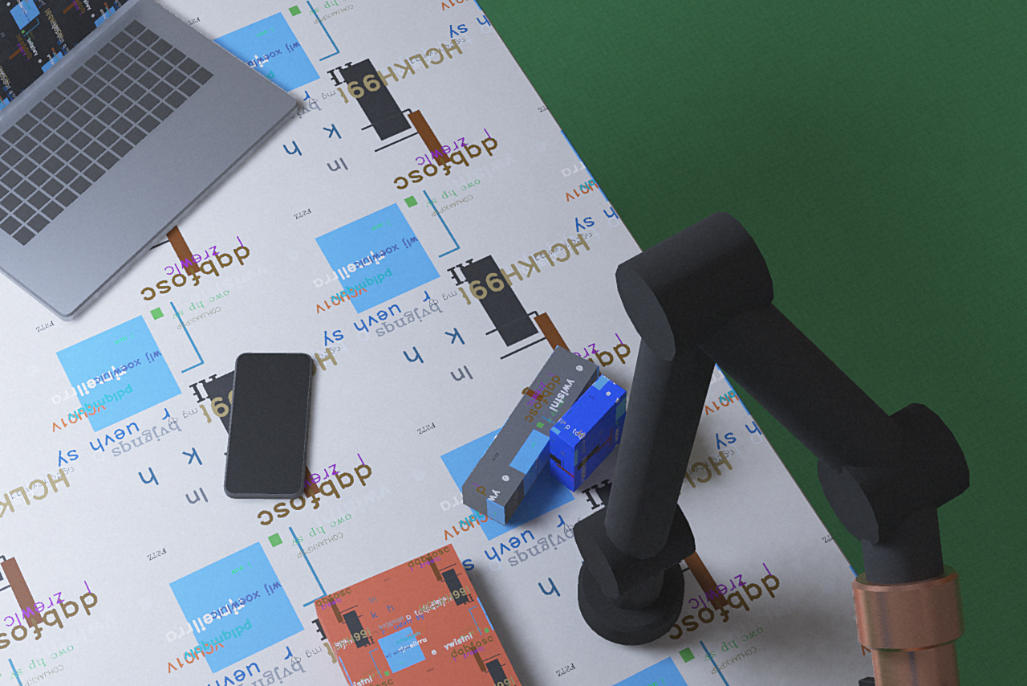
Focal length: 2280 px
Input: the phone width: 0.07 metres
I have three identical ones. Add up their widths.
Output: 0.21 metres
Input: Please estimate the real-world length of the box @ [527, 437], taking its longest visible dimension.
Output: 0.17 metres
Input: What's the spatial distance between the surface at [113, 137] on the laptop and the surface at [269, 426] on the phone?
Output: 0.35 metres
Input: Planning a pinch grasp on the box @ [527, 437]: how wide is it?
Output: 0.04 metres
